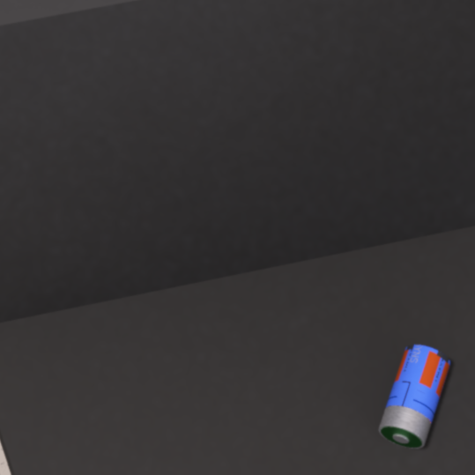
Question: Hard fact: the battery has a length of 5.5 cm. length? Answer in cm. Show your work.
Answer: True size = 5.5 cm (your figure)
So the length is 5.5 cm.
